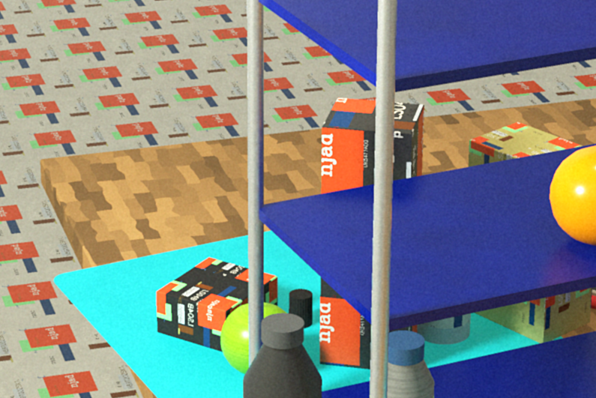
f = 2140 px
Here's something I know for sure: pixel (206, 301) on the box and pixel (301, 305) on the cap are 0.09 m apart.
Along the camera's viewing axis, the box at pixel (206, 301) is 1.86 m out.
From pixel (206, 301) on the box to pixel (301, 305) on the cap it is 0.09 m.
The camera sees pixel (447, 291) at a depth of 1.55 m.
